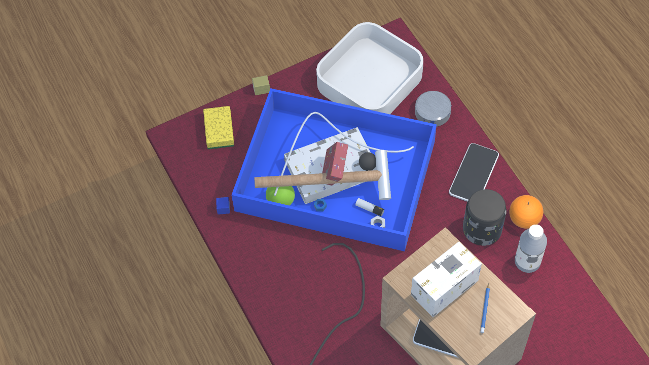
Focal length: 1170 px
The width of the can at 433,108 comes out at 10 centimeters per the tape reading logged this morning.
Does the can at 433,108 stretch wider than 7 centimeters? Yes.
